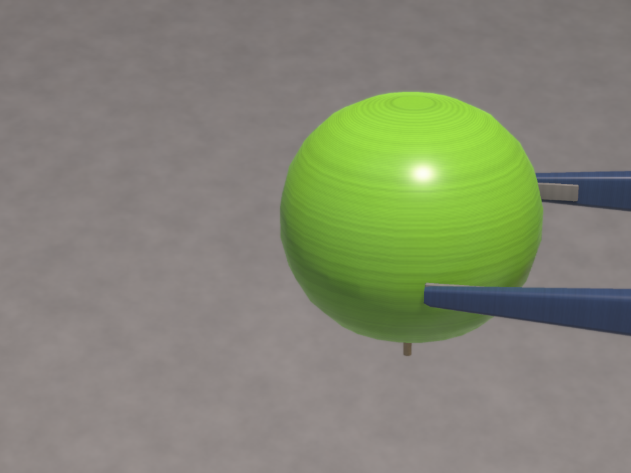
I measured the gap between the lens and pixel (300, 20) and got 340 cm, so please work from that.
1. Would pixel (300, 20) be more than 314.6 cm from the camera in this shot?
yes
